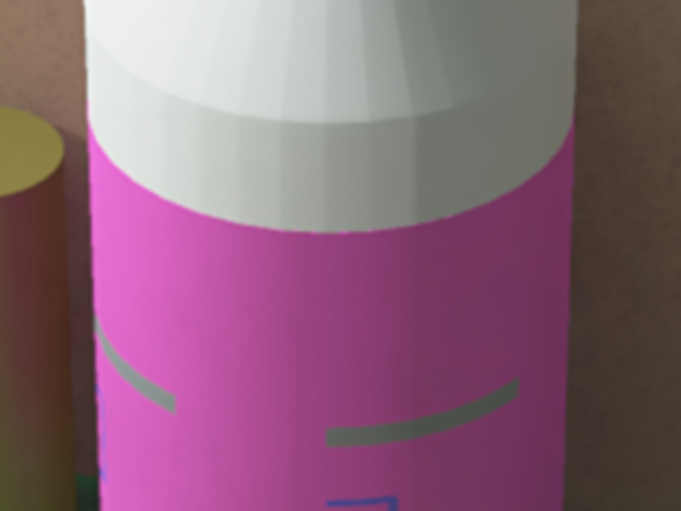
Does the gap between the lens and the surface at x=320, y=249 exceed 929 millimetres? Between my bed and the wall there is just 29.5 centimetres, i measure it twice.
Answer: no
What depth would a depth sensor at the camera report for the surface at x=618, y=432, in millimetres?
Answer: 751 millimetres
